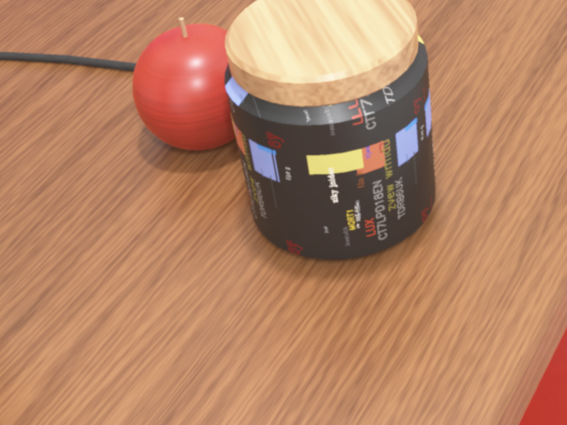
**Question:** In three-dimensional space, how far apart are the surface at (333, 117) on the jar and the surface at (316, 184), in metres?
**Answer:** 0.035

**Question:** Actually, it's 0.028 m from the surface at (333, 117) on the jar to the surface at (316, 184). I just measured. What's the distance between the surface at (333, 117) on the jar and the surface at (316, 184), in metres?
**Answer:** 0.028

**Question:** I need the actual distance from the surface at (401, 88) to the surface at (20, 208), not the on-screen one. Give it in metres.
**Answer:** 0.18

